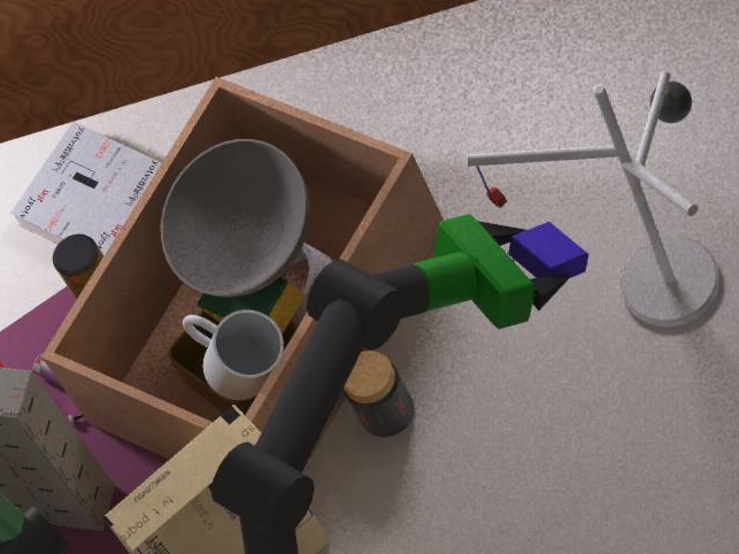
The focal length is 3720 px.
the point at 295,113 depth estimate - 411 cm
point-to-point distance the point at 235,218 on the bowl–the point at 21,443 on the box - 37 cm
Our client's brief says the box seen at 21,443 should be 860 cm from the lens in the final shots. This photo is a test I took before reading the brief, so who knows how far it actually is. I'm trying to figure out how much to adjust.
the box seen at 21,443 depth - 393 cm
